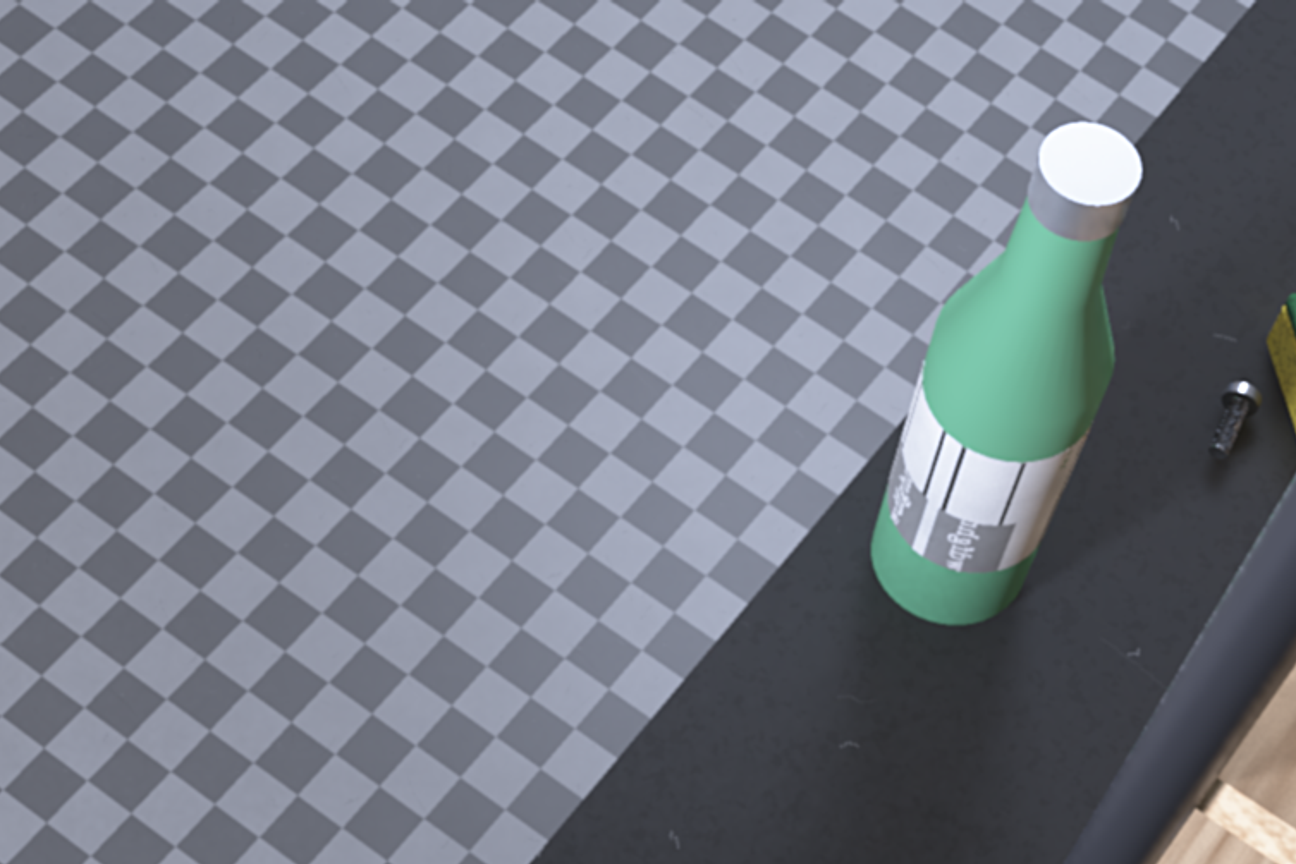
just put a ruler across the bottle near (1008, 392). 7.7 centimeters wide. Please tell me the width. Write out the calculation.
True span = 7.7 cm (your figure)
Answer: 7.7 cm
